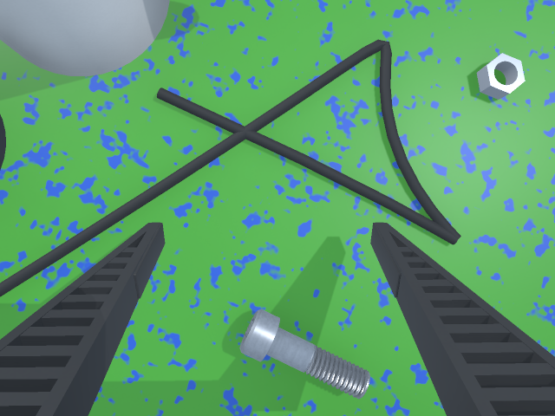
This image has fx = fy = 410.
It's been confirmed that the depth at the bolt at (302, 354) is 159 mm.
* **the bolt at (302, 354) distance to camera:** 159 mm
